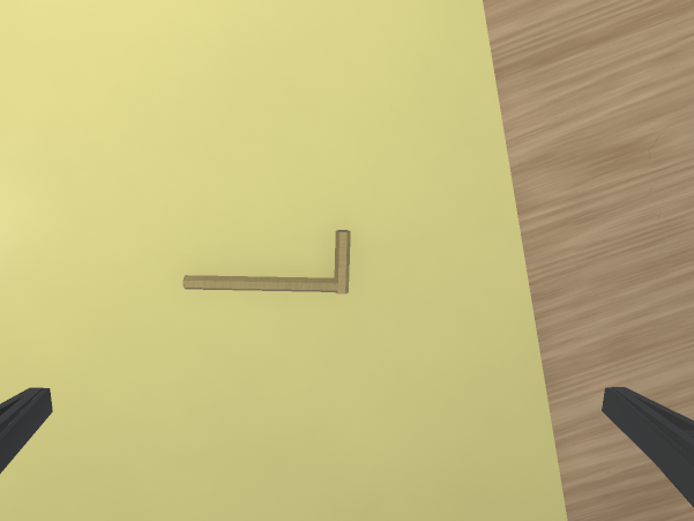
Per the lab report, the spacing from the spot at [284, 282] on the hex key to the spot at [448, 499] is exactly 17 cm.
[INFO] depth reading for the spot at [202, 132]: 28.3 cm
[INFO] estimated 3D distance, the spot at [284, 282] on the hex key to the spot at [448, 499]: 17 cm
